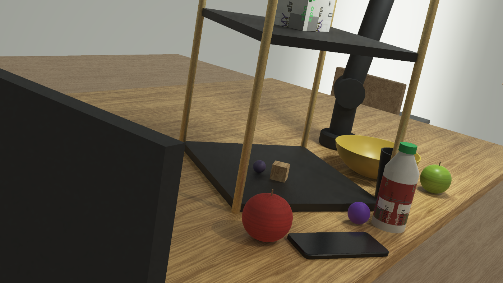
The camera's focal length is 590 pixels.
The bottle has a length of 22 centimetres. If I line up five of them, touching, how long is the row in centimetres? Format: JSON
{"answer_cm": 110}

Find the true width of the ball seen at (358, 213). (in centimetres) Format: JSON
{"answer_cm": 5.3}

